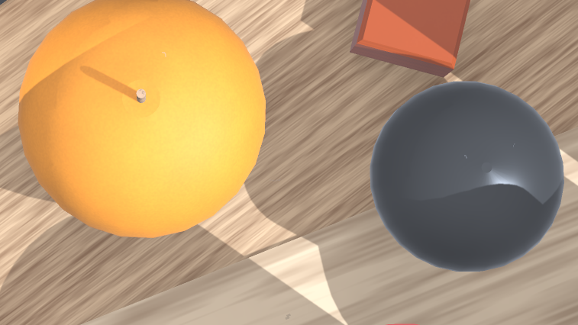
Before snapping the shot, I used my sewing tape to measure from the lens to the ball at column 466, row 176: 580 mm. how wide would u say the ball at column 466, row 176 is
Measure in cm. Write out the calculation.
Depth ≈ 58.0 cm (your figure)
Opposite edges: (370, 176), (563, 176)
Size in pixels = 563 - 370 = 193 px
Focal length ≈ 1510 px
True size = depth * size in pixels / focal length = 58.0 * 193 / 1510 = 7.4 cm
